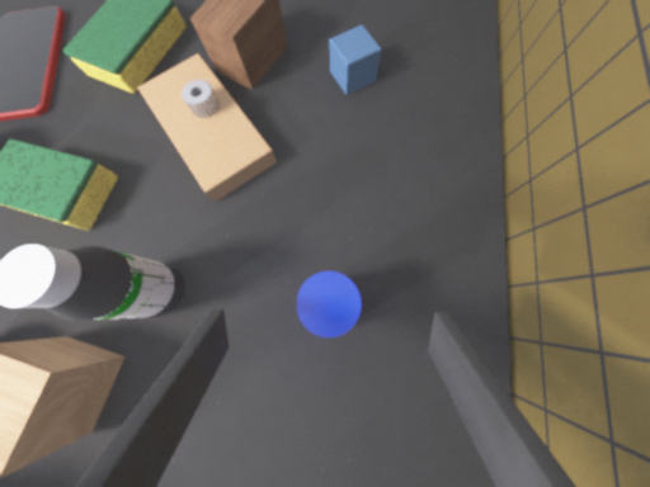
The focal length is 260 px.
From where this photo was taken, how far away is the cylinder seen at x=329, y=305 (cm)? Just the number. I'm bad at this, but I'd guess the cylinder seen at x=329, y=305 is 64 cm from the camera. 14.9
